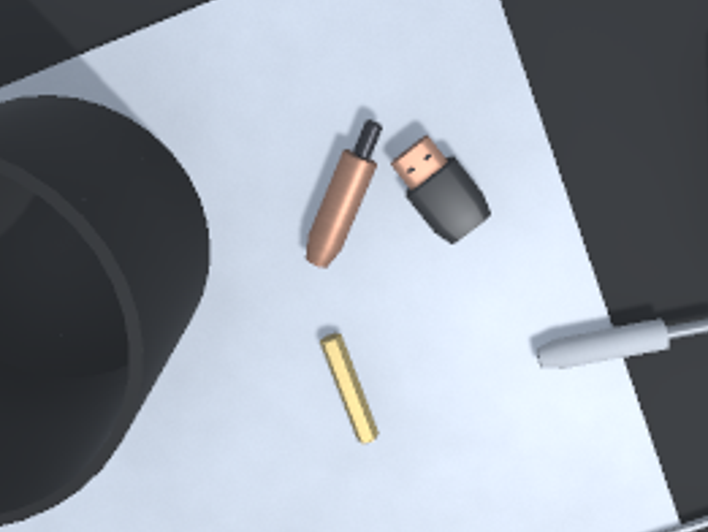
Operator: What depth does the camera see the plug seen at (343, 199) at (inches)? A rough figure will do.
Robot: 11 in
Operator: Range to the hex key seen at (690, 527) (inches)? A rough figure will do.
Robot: 12 in
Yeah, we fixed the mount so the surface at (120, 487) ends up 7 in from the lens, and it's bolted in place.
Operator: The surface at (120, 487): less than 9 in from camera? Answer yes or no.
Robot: yes
